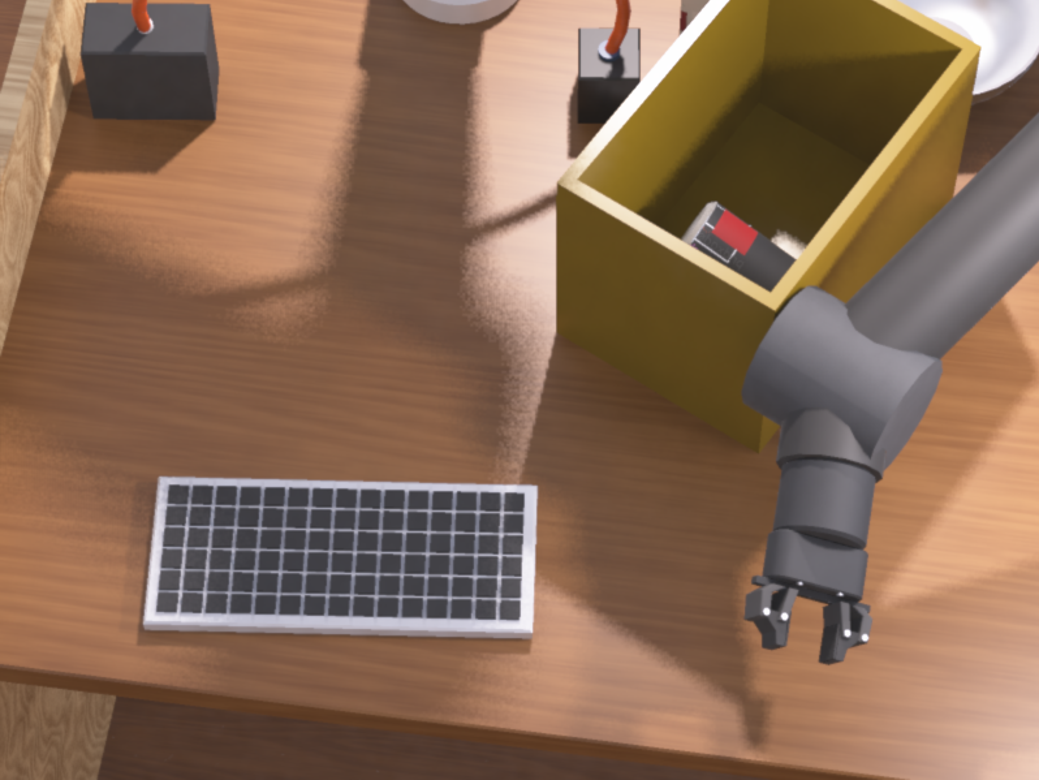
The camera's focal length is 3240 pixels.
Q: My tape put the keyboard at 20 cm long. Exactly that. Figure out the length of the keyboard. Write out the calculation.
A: Physical span ~ 20.0 cm (your figure)
No estimate is needed, so the answer is 20.0 cm.
